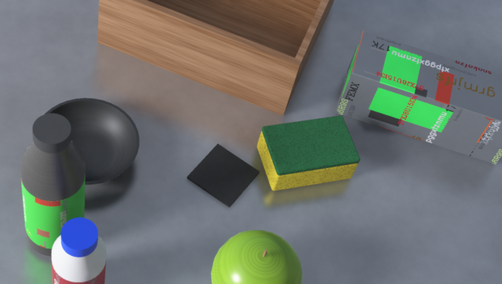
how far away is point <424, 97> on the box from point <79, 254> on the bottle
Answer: 40.1 centimeters
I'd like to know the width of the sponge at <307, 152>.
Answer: 6.6 centimeters
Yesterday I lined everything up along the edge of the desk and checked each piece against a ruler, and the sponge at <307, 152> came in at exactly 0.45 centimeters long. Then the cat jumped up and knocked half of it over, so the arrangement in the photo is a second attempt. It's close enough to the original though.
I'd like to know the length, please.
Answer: 0.45 centimeters can't be right. It looks like about 9.6 centimeters.
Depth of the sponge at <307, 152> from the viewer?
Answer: 89.3 centimeters
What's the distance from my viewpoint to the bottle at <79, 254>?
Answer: 71.9 centimeters
